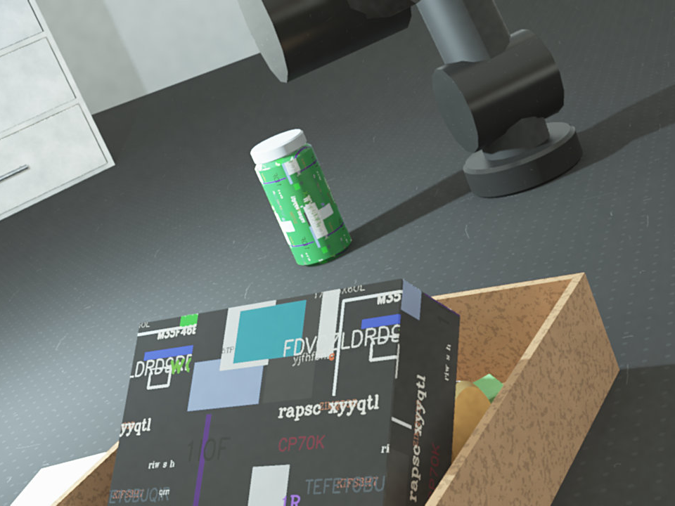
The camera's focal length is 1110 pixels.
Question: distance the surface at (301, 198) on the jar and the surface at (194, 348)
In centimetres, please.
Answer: 51.2

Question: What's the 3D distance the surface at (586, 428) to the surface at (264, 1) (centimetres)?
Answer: 38

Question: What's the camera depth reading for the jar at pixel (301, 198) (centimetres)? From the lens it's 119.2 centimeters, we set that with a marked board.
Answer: 119.2

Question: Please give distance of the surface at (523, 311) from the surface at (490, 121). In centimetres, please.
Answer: 44.4

